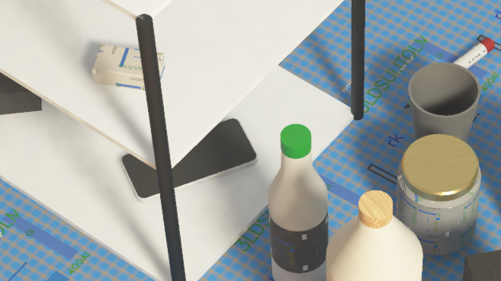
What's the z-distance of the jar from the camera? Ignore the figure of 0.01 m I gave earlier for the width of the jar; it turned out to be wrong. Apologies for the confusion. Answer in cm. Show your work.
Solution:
Actual span ≈ 8.5 cm
Endpoints: (396, 192), (478, 196)
Span in pixels = sqrt((478 - 396)^2 + (196 - 192)^2) = 82 px
Focal length ≈ 1760 px
Depth = focal length * actual span / span in pixels = 1760 * 8.5 / 82 = 182.4 cm
